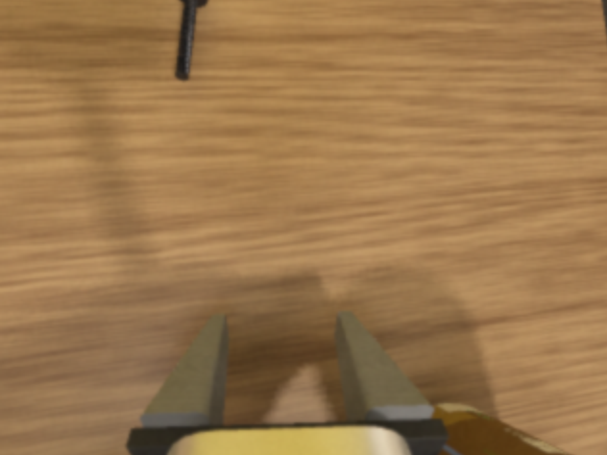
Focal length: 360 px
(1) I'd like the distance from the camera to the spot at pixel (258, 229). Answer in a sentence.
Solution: The scene depth at the spot at pixel (258, 229) is 16.3 cm.
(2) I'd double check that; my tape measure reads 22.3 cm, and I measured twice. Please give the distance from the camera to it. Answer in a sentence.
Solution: In camera coordinates, the spot at pixel (258, 229) has a depth of 22.3 cm.
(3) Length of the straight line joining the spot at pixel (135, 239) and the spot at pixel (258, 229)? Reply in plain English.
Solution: Straight-line distance, the spot at pixel (135, 239) to the spot at pixel (258, 229): 7.2 cm.
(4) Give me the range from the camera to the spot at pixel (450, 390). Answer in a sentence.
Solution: Relative to the camera, the spot at pixel (450, 390) sits at a depth of 23.3 cm.
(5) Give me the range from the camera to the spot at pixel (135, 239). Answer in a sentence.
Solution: Seen from the camera, the spot at pixel (135, 239) lies at a depth of 20.5 cm.
